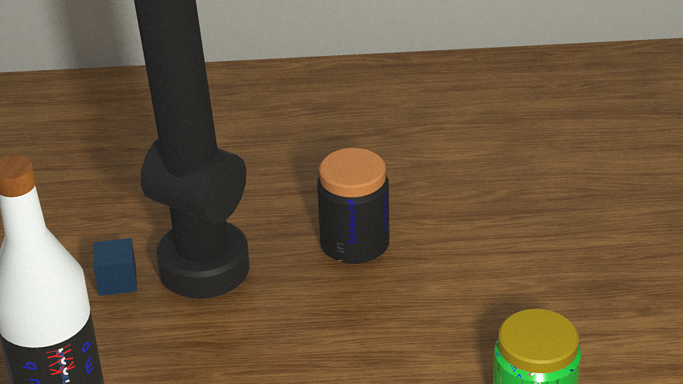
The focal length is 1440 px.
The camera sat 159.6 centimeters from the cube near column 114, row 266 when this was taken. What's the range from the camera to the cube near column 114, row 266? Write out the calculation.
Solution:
Distance = 159.6 cm (your figure)
Answer: 159.6 cm
